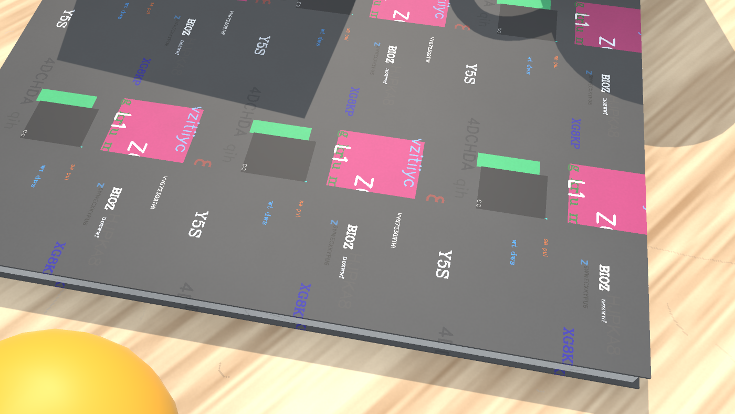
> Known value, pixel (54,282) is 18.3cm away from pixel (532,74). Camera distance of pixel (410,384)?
20.9cm.
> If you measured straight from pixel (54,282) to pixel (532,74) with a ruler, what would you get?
It comes to 18.3cm.
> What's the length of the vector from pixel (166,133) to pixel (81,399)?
It comes to 11.6cm.
